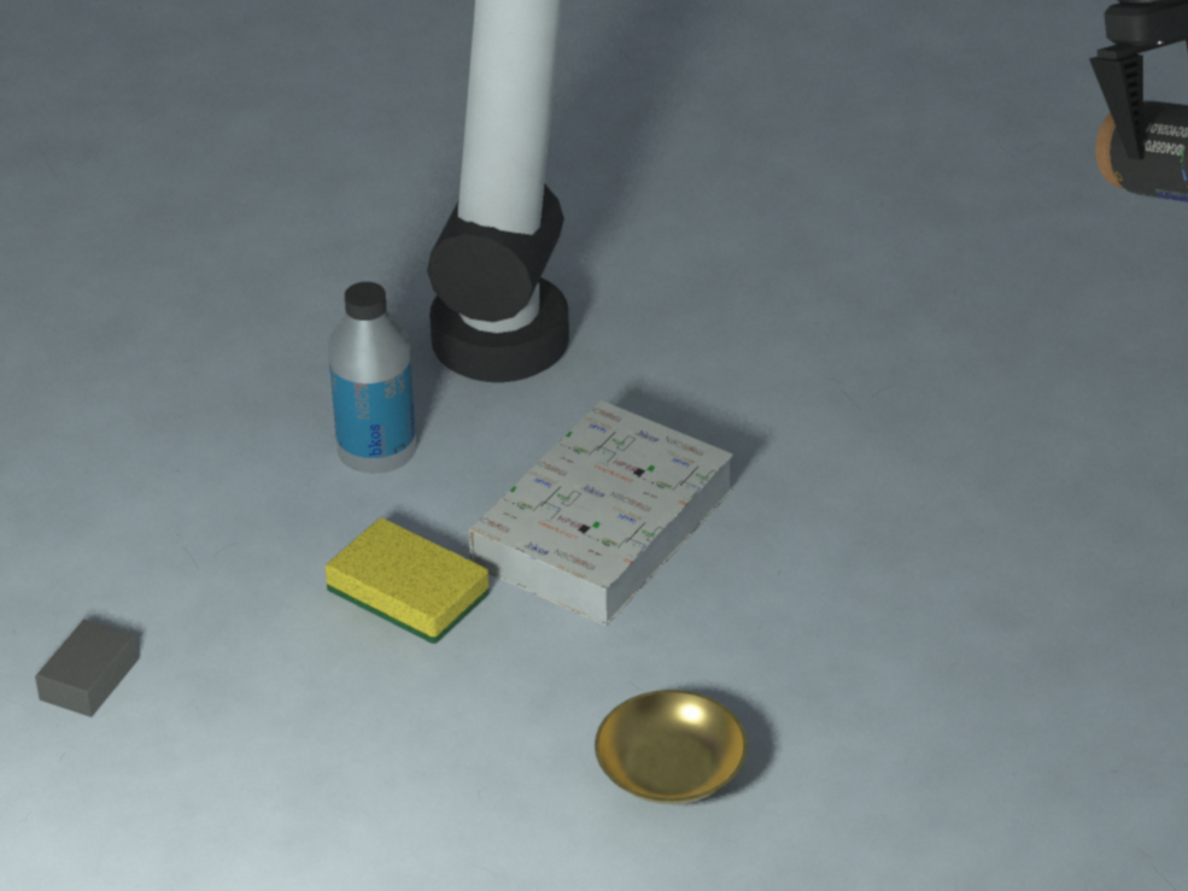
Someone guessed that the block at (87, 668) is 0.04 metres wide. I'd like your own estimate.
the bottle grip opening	0.06 metres
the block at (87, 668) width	0.07 metres
